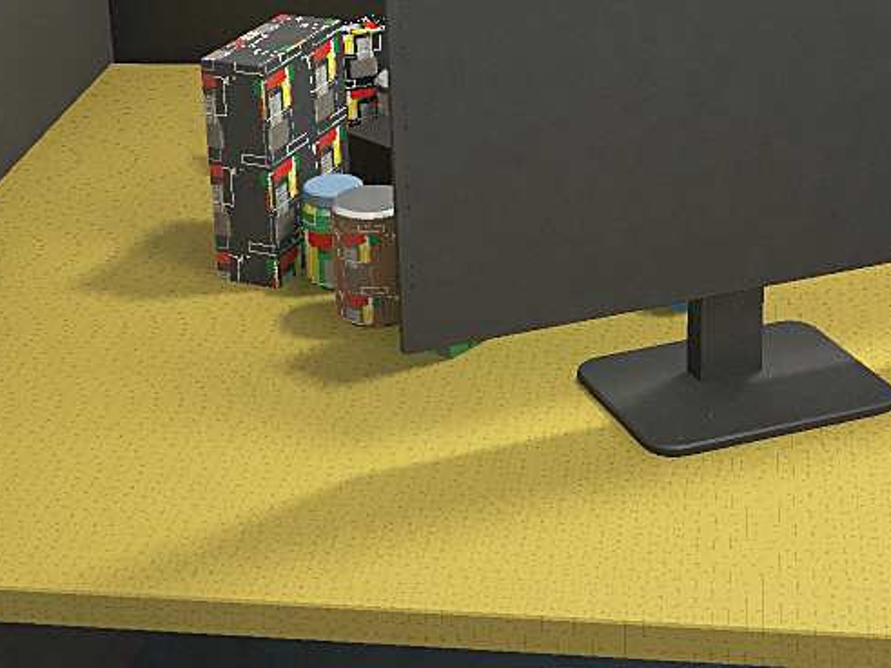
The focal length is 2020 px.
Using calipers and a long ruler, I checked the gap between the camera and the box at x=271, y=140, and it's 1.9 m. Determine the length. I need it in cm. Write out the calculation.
Distance: about 190.0 cm (as stated)
Edges: (269, 23), (284, 282)
Size in pixels = sqrt((284 - 269)^2 + (282 - 23)^2) = 259 px
Real size = distance * size in pixels / focal length = 190.0 * 259 / 2020 = 24.4 cm
